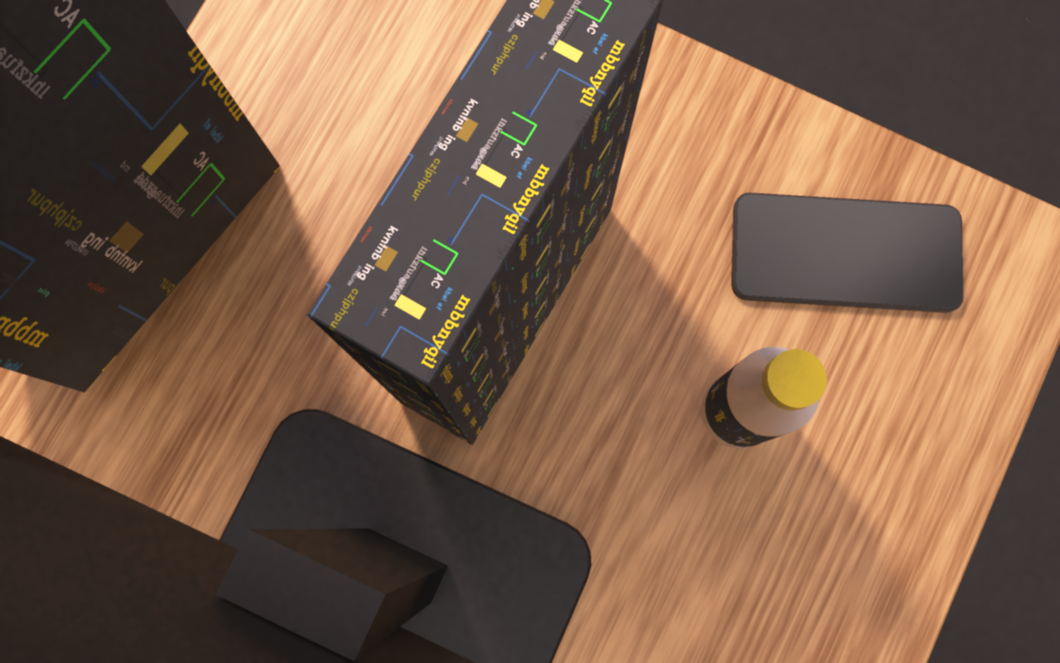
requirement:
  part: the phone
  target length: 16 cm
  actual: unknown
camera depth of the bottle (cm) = 52
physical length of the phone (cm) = 15
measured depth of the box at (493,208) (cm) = 39
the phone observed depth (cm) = 66
